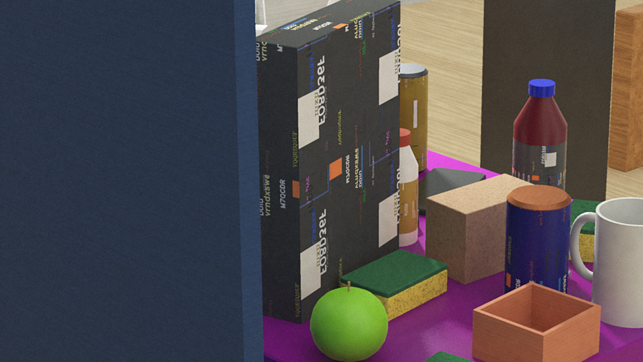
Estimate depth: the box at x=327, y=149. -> About 1.76 m.
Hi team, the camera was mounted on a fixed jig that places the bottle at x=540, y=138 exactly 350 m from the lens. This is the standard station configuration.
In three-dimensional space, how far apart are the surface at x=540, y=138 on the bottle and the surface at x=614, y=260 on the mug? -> Approximately 0.28 m.
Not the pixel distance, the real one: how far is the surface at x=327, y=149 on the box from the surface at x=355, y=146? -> The distance is about 0.06 m.
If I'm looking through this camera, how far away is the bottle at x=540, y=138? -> That 350 m doesn't fit this picture. I'd estimate 1.99 m.
